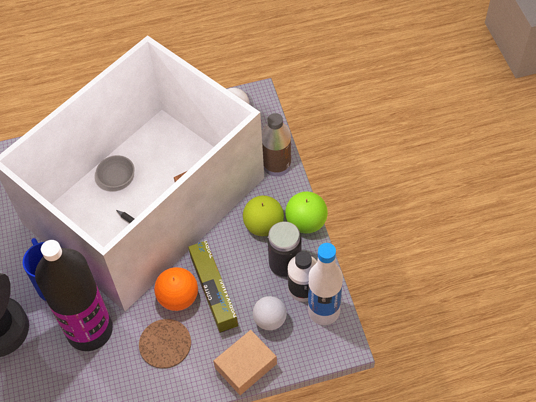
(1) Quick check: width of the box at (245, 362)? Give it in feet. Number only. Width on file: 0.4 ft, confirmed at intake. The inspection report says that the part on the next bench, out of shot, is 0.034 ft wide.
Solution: 0.4
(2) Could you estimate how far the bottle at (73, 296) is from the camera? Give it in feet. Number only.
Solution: 6.3
